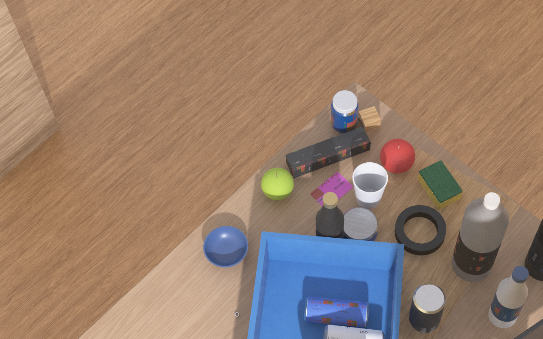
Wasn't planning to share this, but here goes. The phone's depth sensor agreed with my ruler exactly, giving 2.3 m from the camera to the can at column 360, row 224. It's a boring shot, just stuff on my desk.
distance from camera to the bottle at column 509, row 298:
2.1 m
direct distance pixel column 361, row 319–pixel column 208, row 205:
1.1 m
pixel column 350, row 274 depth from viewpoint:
2.3 m
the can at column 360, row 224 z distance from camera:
2.3 m
